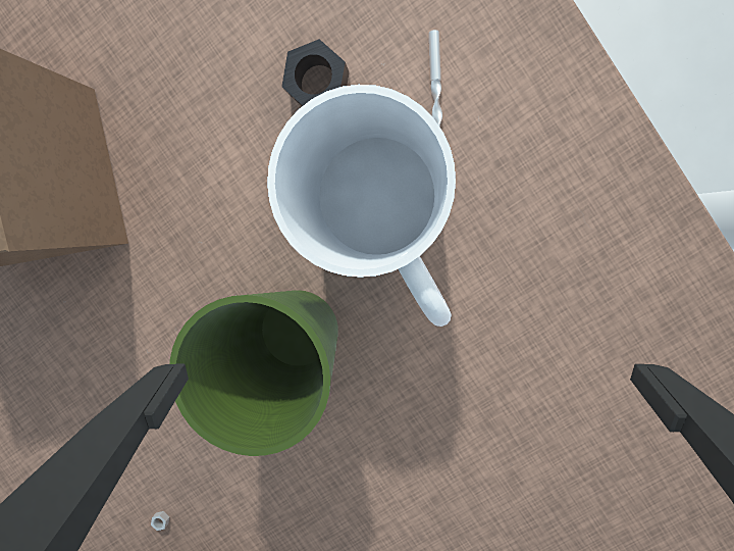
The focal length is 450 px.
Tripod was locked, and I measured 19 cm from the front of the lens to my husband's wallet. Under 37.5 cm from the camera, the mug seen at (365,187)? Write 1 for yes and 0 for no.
1
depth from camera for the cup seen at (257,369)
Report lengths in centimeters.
25.5 cm.
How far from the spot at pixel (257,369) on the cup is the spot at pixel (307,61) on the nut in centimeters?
17.4 cm.
